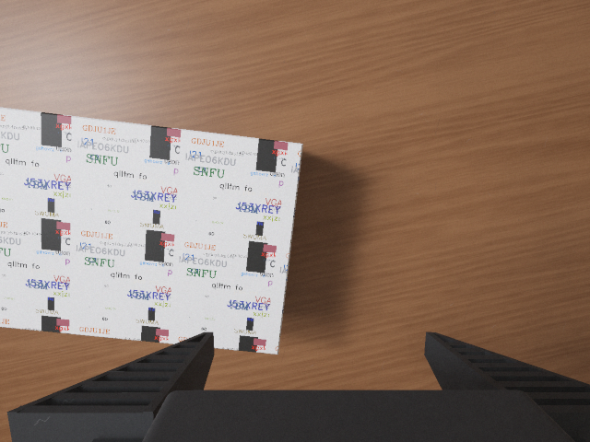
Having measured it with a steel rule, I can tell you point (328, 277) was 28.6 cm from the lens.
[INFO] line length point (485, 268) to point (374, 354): 12.4 cm
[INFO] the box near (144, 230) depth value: 21.1 cm
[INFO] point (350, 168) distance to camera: 27.2 cm
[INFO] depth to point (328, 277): 28.6 cm
